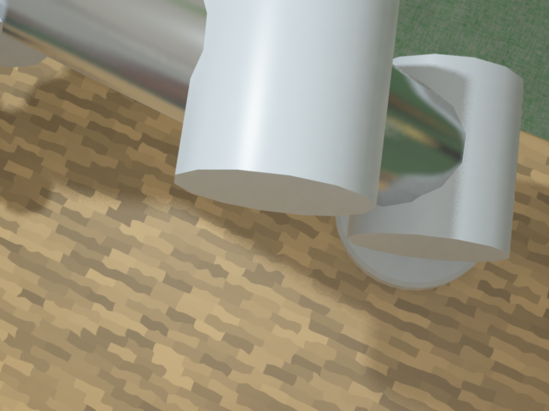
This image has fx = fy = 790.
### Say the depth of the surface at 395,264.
Close to 65.8 cm.

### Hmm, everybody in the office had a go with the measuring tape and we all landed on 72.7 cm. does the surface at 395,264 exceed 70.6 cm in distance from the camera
yep

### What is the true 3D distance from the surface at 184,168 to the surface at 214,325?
It comes to 38 cm.

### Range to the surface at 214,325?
Depth: 77 cm.

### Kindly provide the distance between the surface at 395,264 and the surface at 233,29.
Straight line: 37.3 cm.

